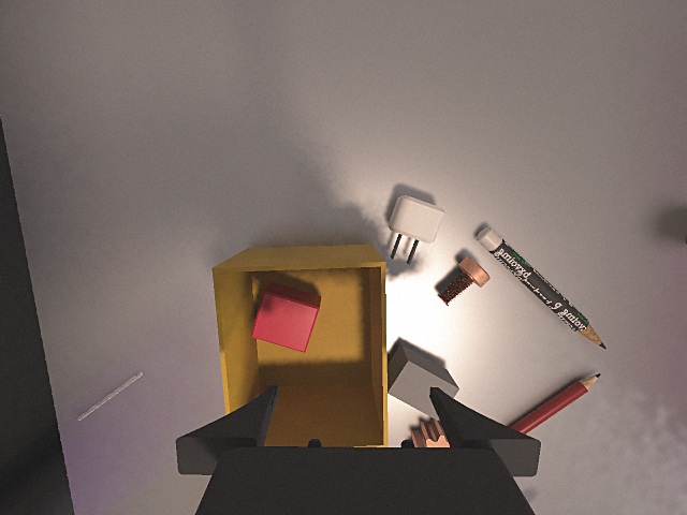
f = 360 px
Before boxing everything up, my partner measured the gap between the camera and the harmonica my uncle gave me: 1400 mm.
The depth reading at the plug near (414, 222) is 241 mm.
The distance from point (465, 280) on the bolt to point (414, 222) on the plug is 59 mm.
